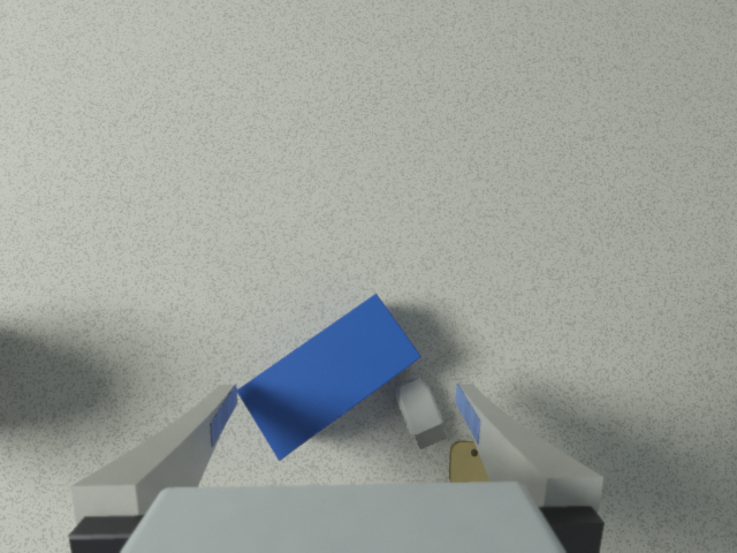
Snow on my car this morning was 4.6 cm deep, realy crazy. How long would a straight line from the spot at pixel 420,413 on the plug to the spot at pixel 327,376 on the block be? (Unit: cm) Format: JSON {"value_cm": 5.7}
